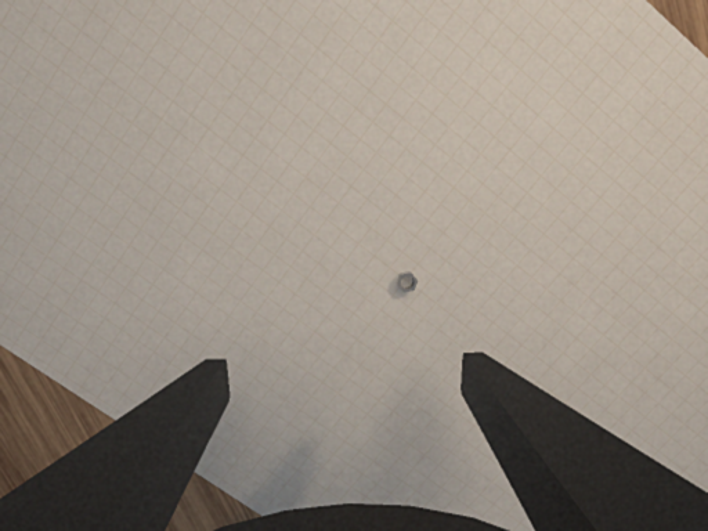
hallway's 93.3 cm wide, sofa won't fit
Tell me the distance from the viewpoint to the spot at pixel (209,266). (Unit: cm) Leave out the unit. 19.6
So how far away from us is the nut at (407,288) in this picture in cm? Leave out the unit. 19.4
